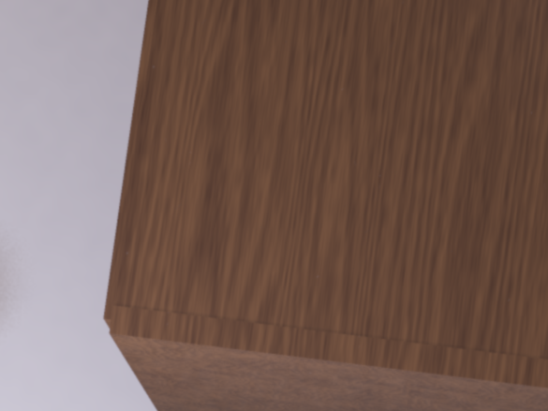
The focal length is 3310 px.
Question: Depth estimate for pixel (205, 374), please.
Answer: approximately 5.1 feet

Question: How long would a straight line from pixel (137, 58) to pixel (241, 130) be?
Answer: approximately 1.8 feet

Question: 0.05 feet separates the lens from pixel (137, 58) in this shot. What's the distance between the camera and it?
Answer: 0.05 feet can't be right. It looks like about 6.6 feet.

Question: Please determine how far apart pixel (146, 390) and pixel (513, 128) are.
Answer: approximately 0.9 feet

